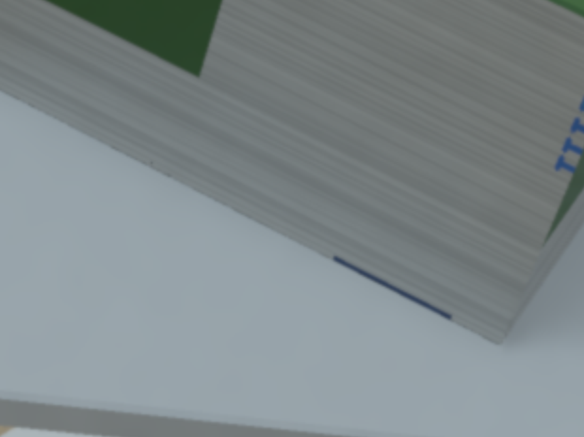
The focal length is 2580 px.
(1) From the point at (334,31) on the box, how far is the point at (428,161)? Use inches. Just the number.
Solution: 1
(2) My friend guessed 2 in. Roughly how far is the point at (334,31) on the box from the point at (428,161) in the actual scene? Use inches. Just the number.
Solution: 1
